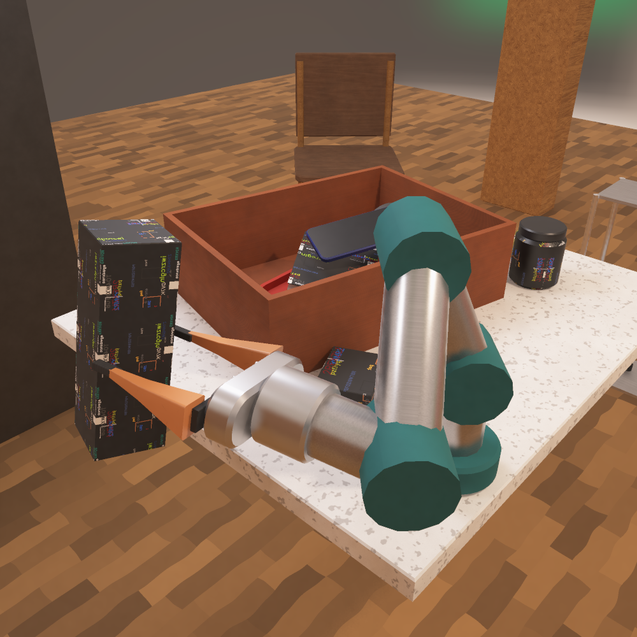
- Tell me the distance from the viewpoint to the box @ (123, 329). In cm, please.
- approx. 56.3 cm
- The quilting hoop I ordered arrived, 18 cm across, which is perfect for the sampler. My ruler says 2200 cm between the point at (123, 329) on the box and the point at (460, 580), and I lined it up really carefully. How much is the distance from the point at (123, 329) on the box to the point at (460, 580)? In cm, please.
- 2200 cm can't be right. It looks like about 127.2 cm.
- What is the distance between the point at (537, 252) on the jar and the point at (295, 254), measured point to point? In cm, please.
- approx. 38.4 cm
